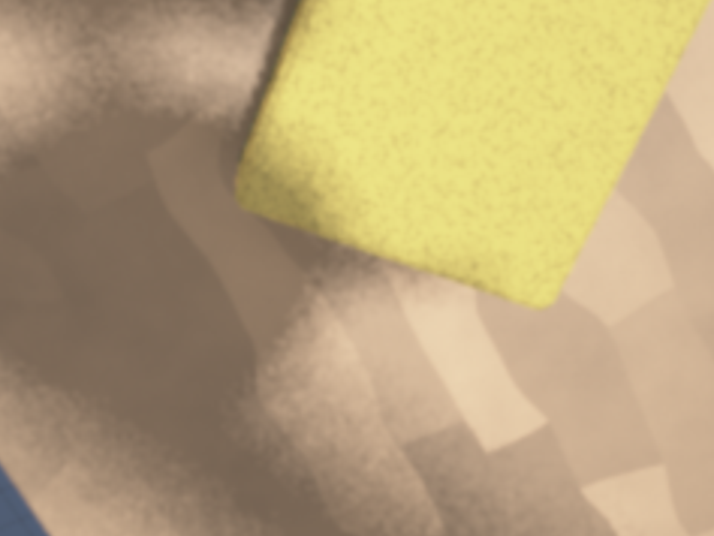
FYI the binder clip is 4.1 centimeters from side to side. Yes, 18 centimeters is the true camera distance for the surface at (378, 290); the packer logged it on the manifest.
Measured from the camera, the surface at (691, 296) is 18.7 centimeters away.
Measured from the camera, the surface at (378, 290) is 18 centimeters away.
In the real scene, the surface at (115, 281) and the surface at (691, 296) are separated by 11.8 centimeters, point to point.
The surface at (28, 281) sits 17.2 centimeters from the camera.
